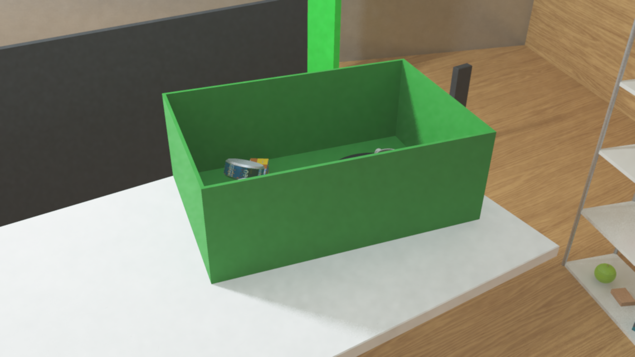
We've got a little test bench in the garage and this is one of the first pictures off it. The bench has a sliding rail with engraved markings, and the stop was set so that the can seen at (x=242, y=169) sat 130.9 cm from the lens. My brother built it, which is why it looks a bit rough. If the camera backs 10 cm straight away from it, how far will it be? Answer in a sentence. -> That comes to 140.9 cm.
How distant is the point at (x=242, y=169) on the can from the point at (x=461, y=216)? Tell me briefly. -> Straight line: 48 cm.
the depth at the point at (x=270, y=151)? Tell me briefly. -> 156.4 cm.
